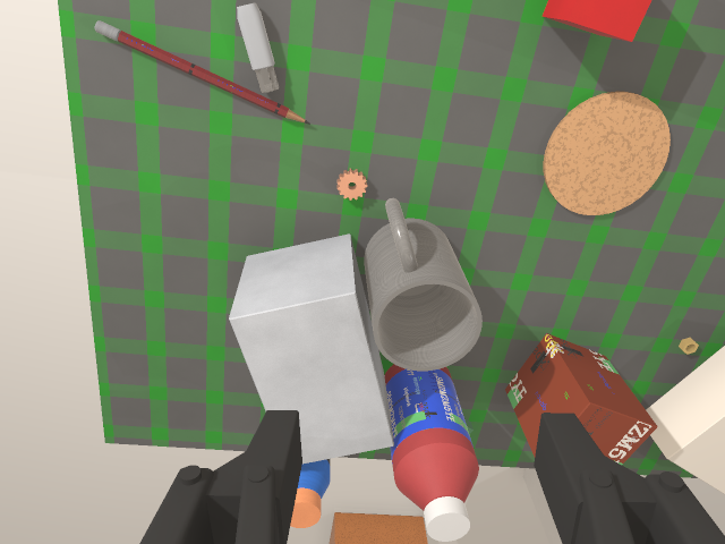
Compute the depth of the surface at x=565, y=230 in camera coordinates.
431 millimetres
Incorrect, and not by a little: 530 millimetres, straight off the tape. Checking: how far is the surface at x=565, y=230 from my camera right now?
530 millimetres
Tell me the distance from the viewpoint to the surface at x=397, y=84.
455 millimetres
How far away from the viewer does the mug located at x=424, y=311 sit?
521 millimetres
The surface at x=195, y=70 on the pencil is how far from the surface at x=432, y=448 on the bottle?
378 millimetres
